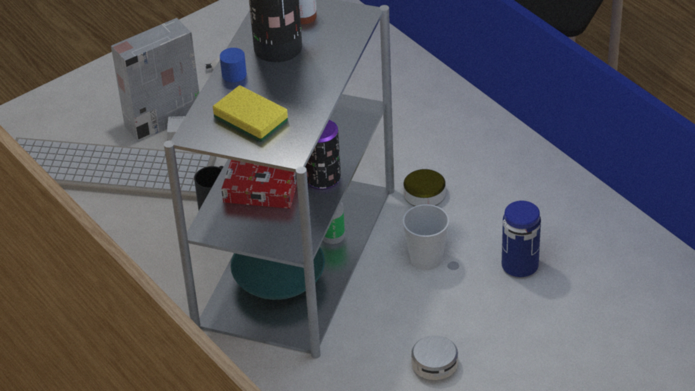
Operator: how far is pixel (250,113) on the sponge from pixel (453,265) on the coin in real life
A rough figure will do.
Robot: 0.6m
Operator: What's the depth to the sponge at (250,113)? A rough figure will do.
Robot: 3m
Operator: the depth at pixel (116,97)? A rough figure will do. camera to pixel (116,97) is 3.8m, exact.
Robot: 3.8m
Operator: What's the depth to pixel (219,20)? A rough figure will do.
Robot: 4m
